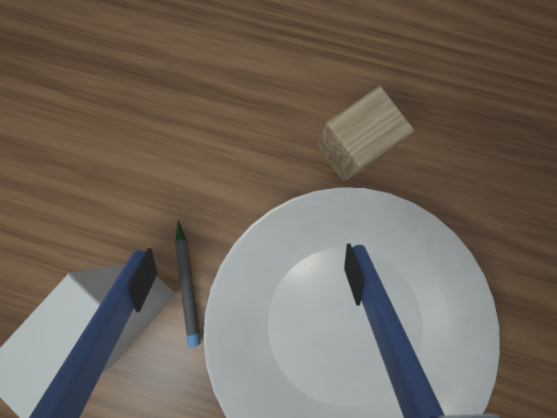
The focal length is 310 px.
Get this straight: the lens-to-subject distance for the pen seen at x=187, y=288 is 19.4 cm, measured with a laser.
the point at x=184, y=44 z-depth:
21.7 cm
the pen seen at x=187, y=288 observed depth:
19.4 cm
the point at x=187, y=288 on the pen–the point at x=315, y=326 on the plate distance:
8.3 cm
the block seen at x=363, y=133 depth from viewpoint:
16.1 cm
